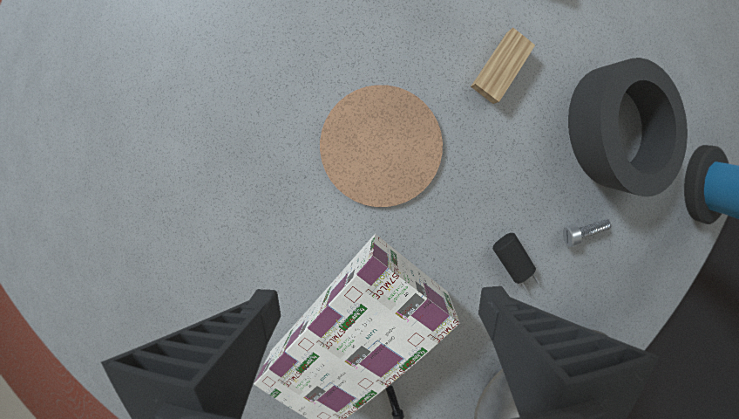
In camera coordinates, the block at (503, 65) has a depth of 215 millimetres.
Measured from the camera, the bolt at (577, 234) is 234 millimetres away.
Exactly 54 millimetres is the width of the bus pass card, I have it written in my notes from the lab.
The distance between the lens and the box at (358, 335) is 221 millimetres.
